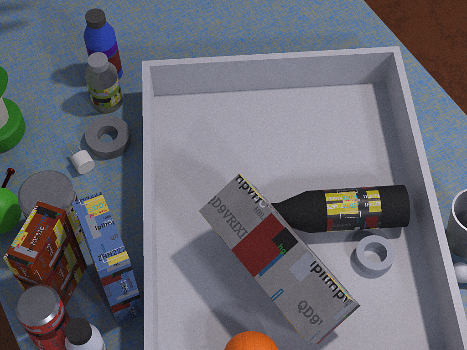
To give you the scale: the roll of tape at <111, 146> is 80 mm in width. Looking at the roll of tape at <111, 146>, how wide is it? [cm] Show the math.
Actual size ~ 8.0 cm, as given
Answer: 8.0 cm
